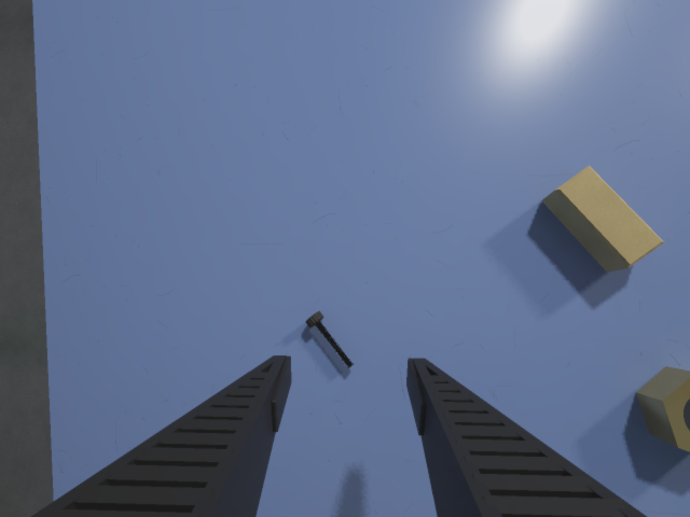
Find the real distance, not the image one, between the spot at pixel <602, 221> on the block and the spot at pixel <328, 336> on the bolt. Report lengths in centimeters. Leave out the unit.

14.1

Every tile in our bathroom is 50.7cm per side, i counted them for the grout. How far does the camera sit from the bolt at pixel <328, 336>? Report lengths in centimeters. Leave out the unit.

18.2

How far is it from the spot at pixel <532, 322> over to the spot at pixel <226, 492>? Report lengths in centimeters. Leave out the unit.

15.9

